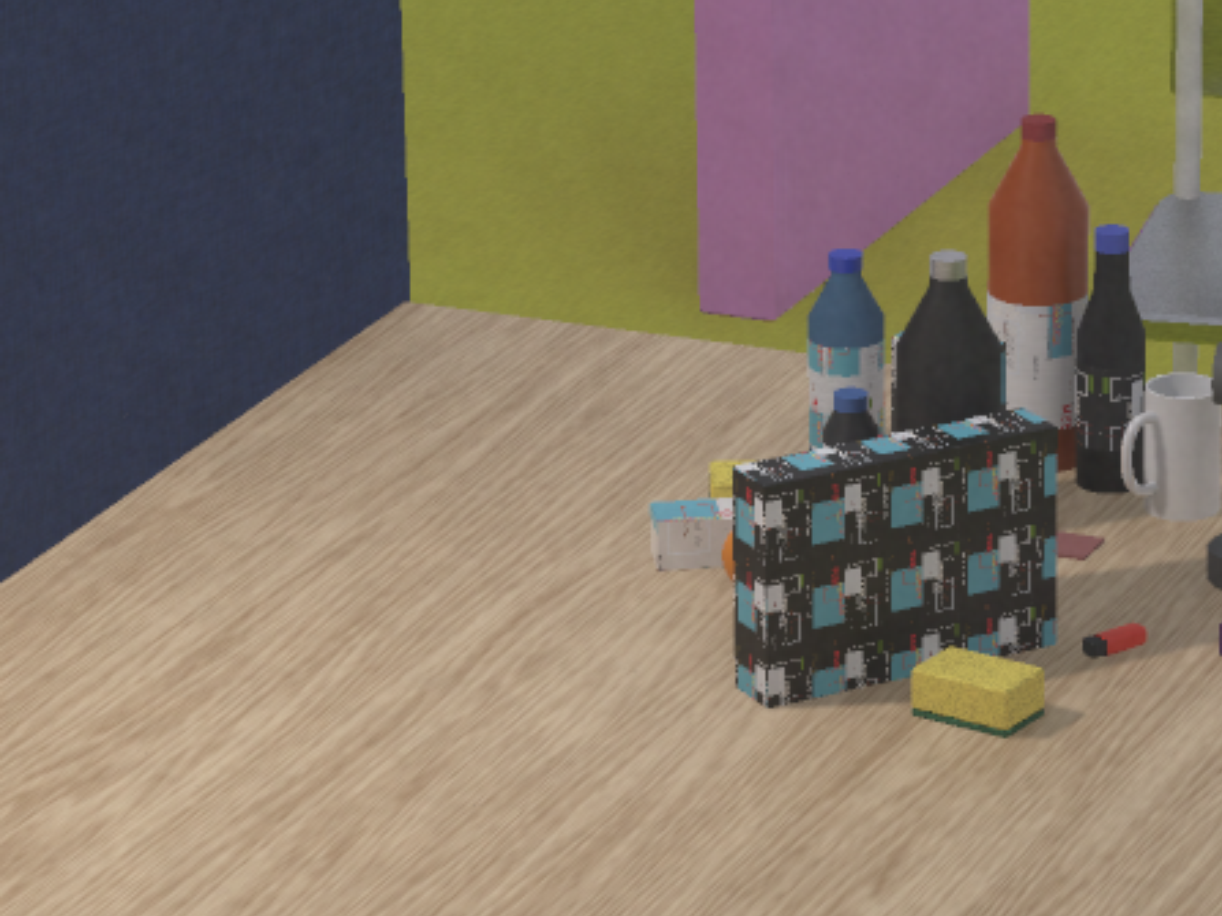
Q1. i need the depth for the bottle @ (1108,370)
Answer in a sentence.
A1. The camera is separated from the bottle @ (1108,370) by 5.57 metres.

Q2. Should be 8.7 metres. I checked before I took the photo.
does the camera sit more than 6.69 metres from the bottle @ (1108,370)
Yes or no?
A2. yes

